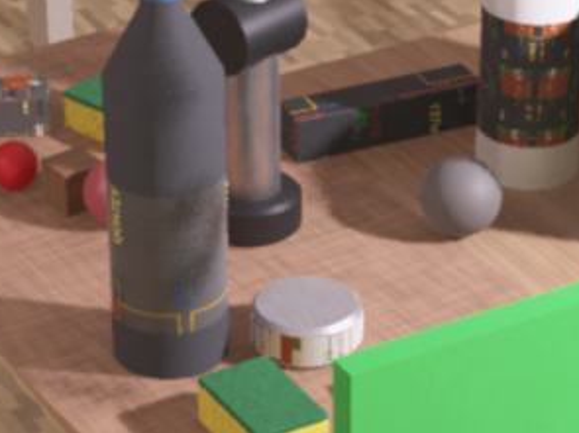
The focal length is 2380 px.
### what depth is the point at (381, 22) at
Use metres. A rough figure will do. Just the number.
4.2

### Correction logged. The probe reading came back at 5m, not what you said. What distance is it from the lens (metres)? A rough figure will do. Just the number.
5

